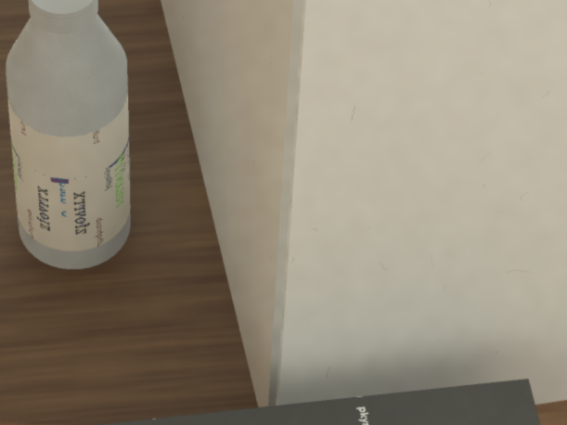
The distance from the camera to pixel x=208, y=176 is 45.5 in.
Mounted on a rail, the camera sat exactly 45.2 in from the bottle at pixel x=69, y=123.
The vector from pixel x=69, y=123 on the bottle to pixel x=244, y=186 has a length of 3.6 in.
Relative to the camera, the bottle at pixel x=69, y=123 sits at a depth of 45.2 in.
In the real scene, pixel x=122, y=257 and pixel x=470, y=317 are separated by 8.4 in, point to point.
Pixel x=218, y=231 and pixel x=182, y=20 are 4.6 in apart.
